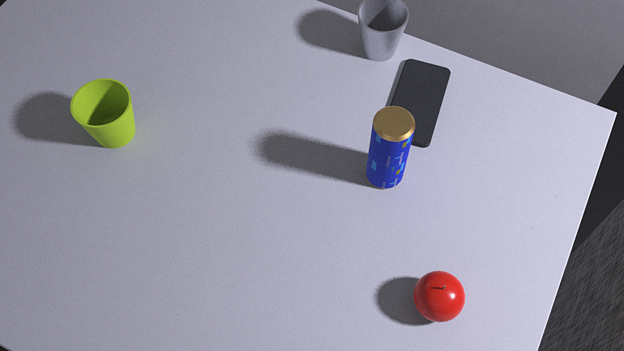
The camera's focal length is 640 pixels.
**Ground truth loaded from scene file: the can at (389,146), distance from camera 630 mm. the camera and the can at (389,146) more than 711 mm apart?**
no

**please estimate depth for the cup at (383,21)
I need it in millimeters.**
around 797 mm

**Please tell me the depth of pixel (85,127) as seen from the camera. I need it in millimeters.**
around 693 mm

